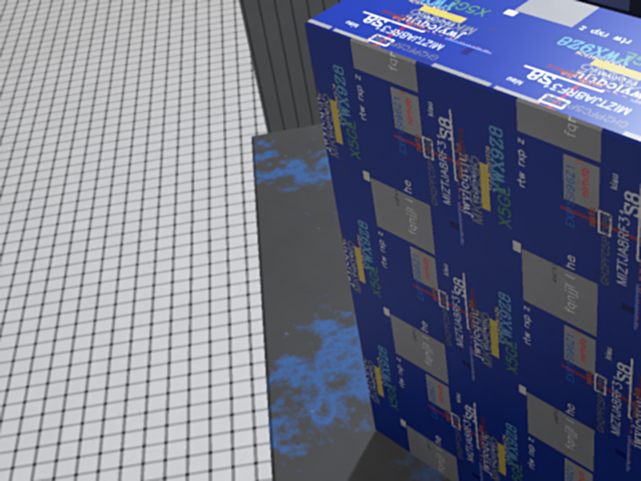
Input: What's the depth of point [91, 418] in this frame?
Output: It's 167.7 cm away.
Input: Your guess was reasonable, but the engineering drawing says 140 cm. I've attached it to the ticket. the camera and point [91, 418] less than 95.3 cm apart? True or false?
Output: false
